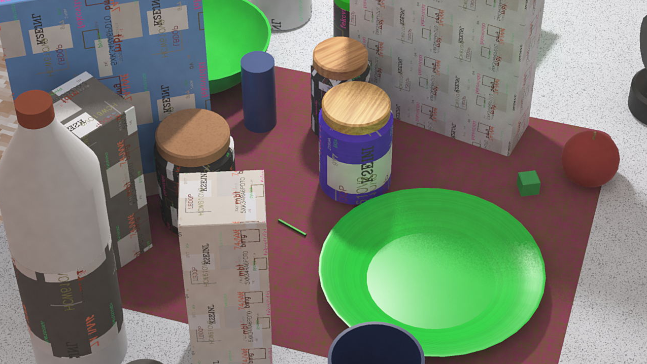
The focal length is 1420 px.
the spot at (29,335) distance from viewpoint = 4.3 feet
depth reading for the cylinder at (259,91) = 5 feet
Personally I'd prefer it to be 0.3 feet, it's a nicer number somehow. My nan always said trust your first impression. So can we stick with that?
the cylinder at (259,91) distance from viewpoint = 5 feet
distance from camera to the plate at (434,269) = 4.6 feet
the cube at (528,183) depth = 4.9 feet
